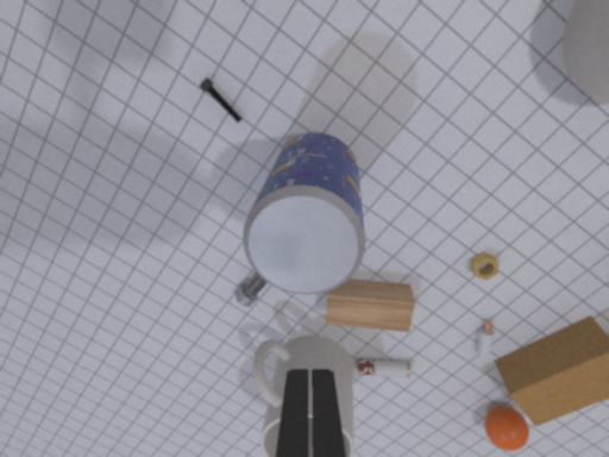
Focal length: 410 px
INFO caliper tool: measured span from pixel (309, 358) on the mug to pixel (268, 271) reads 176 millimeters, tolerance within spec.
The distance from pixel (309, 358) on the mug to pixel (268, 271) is 176 millimeters.
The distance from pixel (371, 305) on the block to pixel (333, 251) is 144 millimeters.
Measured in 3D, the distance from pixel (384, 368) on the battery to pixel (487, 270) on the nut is 135 millimeters.
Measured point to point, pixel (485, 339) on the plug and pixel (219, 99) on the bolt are 307 millimeters apart.
